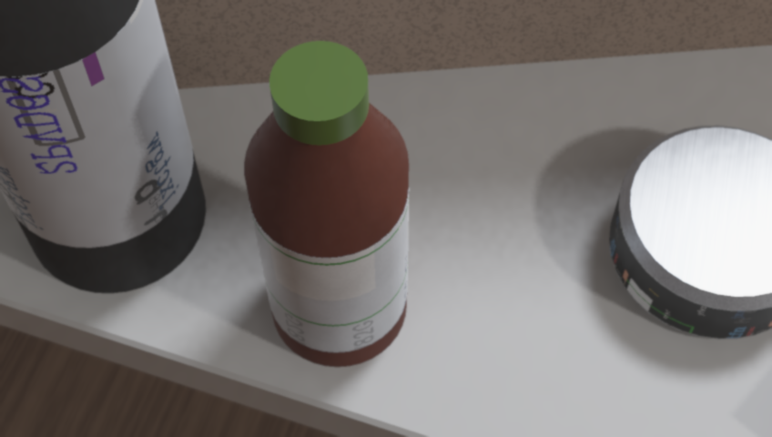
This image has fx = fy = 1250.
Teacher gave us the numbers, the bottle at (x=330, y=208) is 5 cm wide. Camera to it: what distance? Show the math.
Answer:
True span = 5.0 cm (given)
Edge pixels: (249, 204), (408, 204)
Span in pixels = 408 − 249 = 159 px
Distance from the camera = focal length × true span ÷ span in pixels = 1250 × 5.0 ÷ 159 = 39.3 cm
